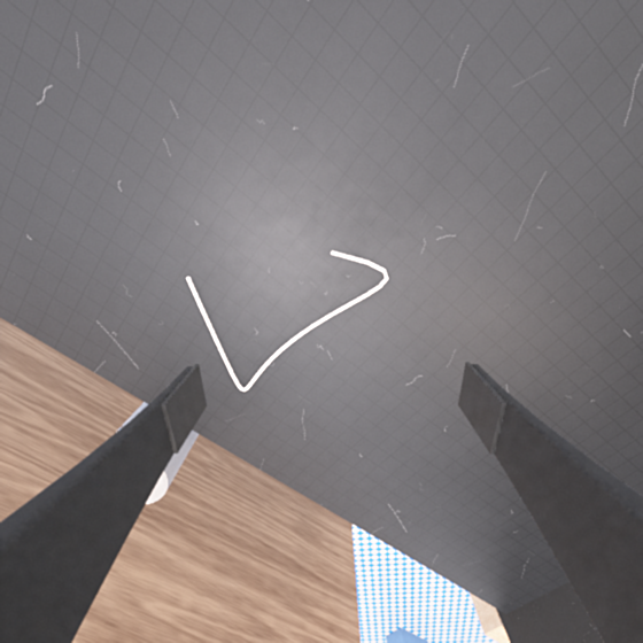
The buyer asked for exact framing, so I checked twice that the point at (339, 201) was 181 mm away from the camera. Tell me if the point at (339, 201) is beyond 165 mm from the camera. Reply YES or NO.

YES.

